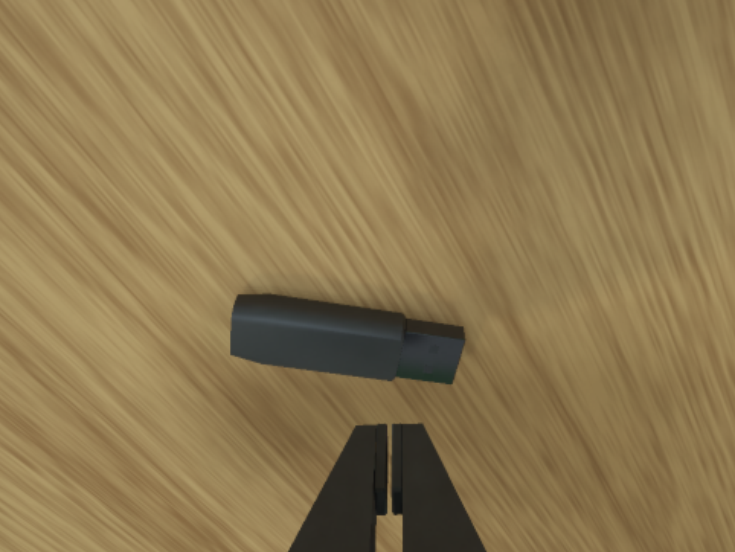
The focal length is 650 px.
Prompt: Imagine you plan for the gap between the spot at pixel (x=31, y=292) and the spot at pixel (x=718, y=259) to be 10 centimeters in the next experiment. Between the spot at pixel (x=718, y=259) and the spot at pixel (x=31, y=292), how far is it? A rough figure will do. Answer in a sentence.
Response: Going straight from the spot at pixel (x=31, y=292) to the spot at pixel (x=718, y=259) covers 13 centimeters.

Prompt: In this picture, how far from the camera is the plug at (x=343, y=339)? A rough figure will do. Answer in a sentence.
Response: The plug at (x=343, y=339) is at a depth of 12 centimeters.

